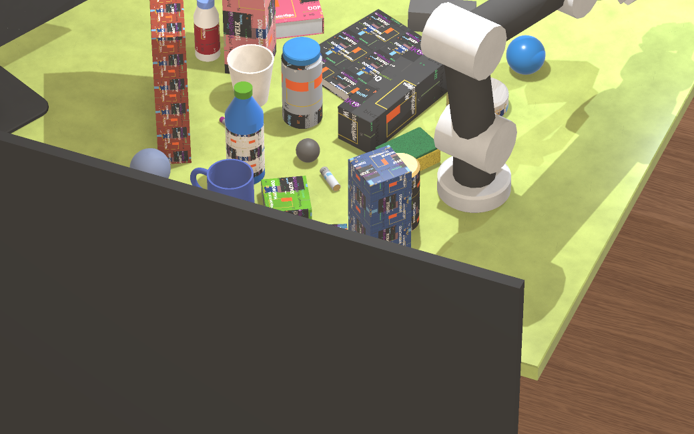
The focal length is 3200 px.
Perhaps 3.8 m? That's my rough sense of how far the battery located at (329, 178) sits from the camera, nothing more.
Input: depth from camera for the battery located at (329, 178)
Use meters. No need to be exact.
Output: 5.2
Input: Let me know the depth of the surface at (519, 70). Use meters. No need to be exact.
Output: 5.4
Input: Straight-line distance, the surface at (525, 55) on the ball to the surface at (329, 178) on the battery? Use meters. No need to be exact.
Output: 0.4
